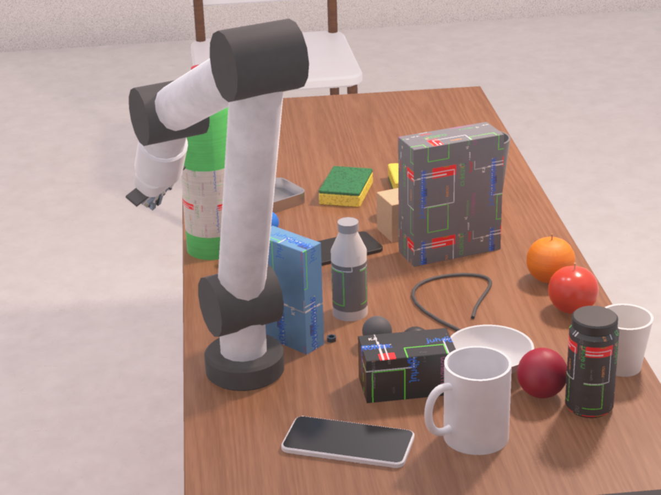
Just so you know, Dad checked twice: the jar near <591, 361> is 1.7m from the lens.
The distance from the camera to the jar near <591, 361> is 1.7m.
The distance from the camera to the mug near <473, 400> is 1.64m.
